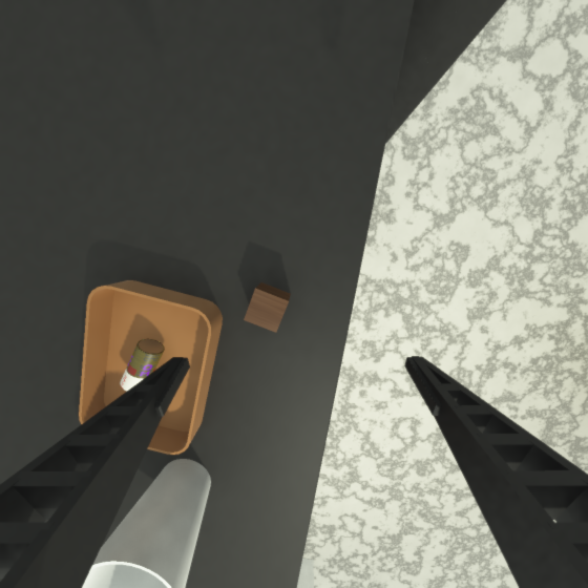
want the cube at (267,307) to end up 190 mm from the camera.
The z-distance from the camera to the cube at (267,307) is 220 mm.
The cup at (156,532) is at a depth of 217 mm.
